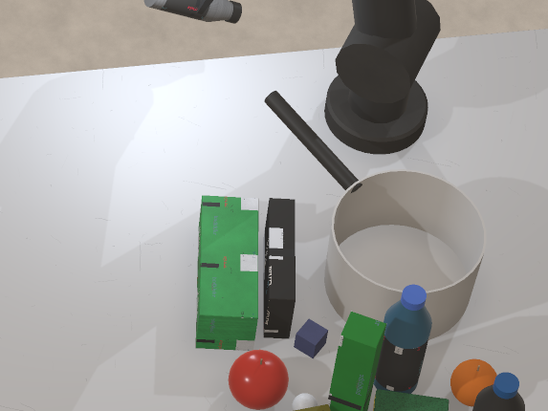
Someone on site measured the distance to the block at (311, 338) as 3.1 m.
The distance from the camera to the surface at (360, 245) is 3.2 m.
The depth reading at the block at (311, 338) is 3.1 m.
